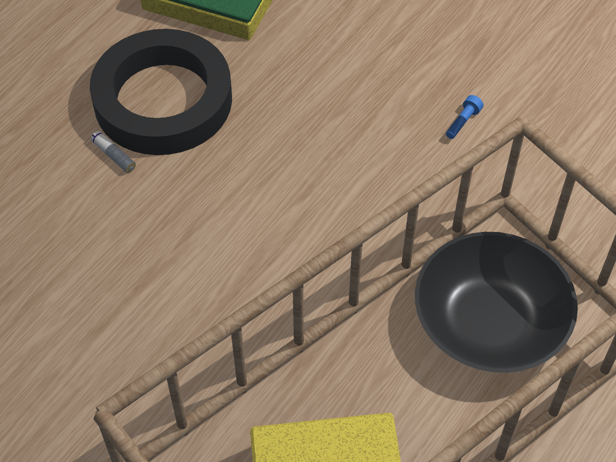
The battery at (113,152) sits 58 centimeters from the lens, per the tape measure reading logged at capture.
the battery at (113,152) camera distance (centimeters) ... 58
